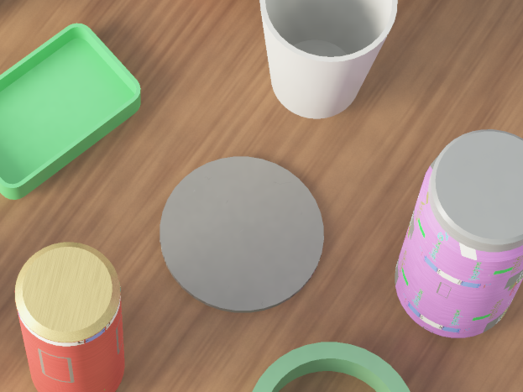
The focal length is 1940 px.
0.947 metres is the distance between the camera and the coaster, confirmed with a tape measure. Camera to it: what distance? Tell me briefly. The camera is 0.947 metres from the coaster.
